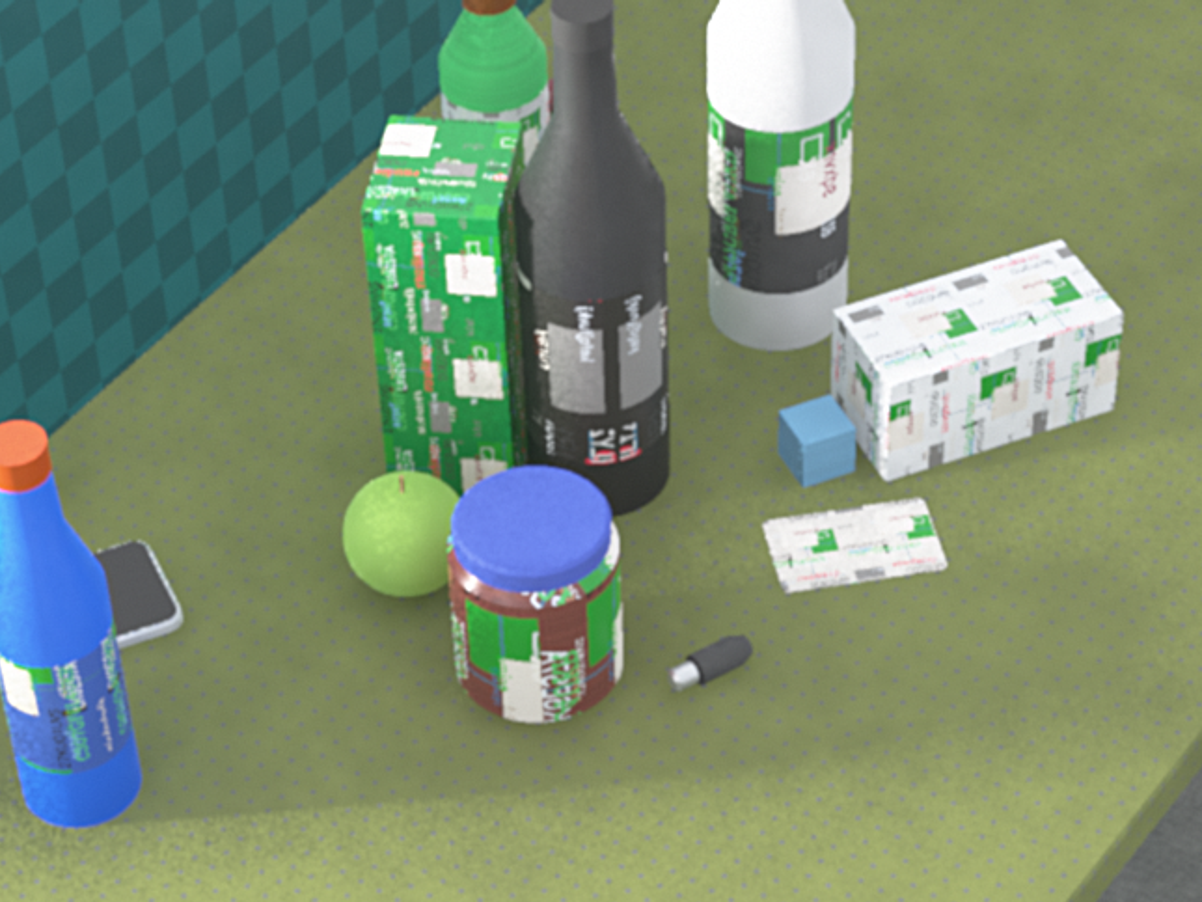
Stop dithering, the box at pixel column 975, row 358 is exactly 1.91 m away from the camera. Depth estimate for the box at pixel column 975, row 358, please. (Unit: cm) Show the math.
Distance from the camera = 191.0 cm (your figure)
No estimate is needed, so the answer is 191.0 cm.
